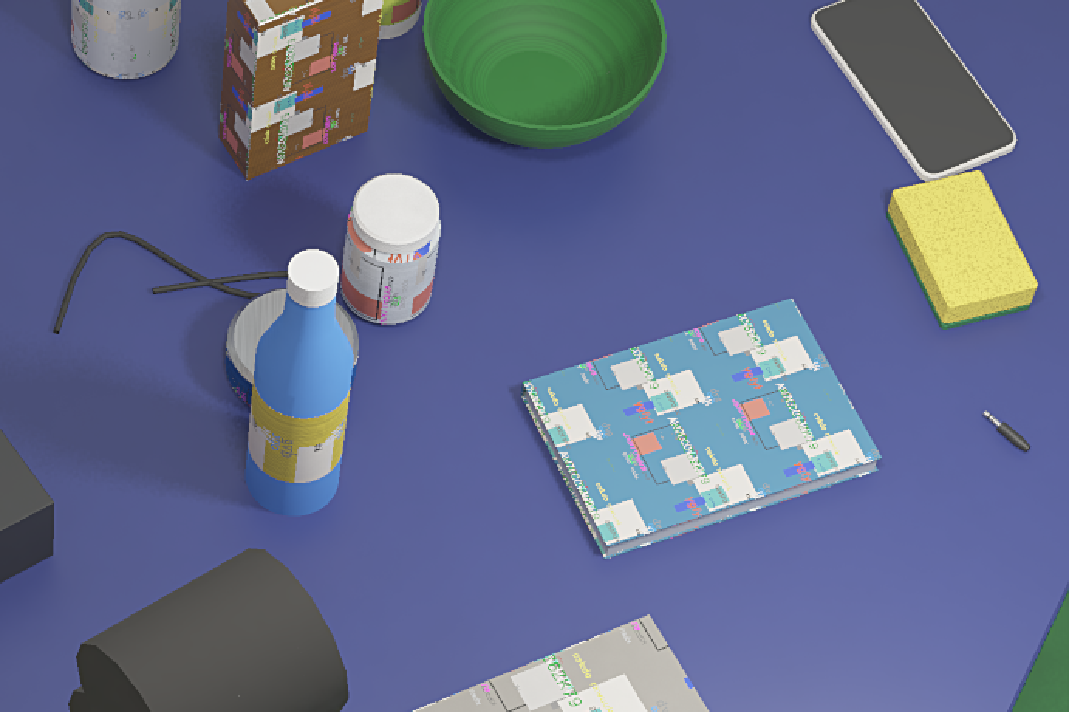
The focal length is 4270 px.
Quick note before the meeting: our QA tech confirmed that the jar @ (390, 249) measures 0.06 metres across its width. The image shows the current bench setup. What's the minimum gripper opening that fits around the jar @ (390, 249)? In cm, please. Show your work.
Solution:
Physical span ~ 6.0 cm (your figure)
No estimate is needed, so the answer is 6.0 cm.
